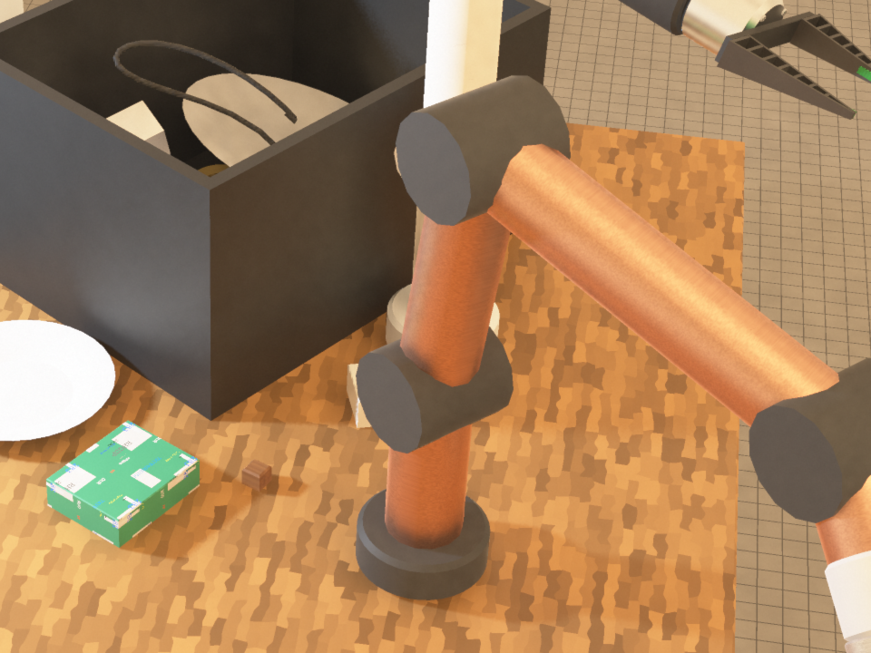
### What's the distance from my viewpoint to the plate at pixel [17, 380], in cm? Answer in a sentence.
The plate at pixel [17, 380] sits 173 cm from the camera.

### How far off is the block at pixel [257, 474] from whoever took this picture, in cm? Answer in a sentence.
The range from the camera to the block at pixel [257, 474] is 163 cm.

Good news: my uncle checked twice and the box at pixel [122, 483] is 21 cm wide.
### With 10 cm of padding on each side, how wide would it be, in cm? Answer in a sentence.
Going by the figure you gave, it's 41 cm.

